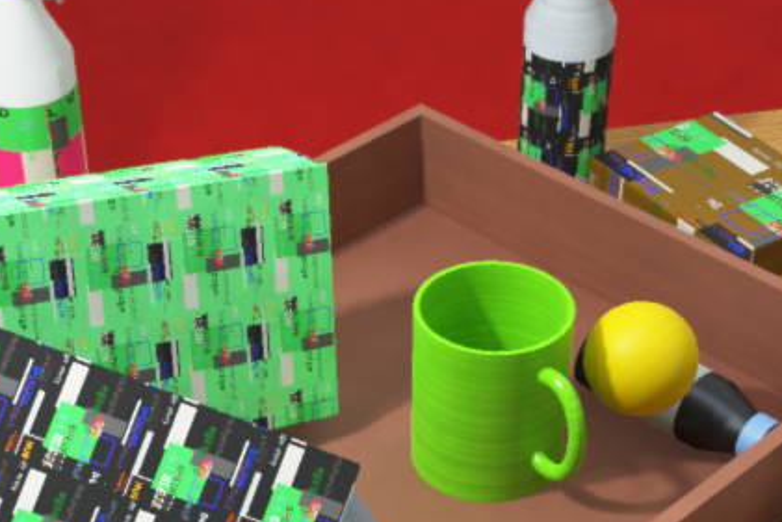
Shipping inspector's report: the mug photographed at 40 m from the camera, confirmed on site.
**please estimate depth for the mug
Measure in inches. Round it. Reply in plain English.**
It looks closer to 40 inches, so I'd double-check that 40 m.

